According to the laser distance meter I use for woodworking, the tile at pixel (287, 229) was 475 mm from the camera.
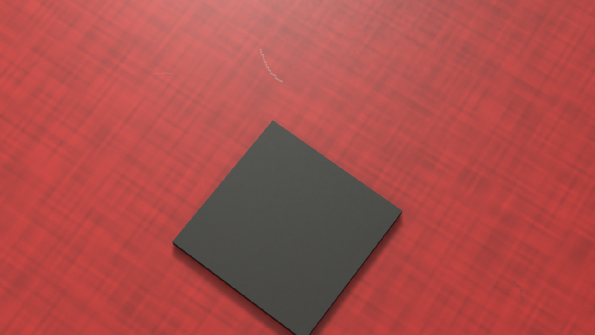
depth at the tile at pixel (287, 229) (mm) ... 475
